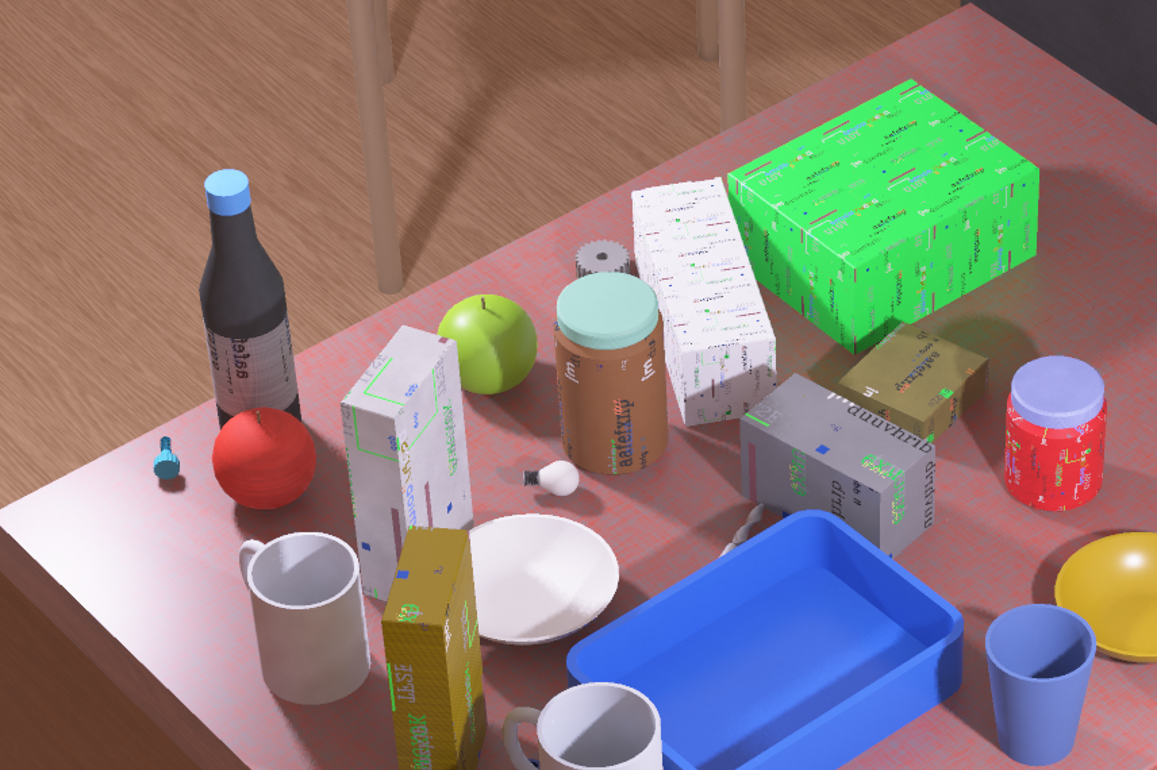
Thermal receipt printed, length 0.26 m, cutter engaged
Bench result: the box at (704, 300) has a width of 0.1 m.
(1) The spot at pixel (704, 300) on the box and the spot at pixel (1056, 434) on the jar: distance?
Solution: ~0.39 m
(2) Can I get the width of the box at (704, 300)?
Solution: 0.1 m
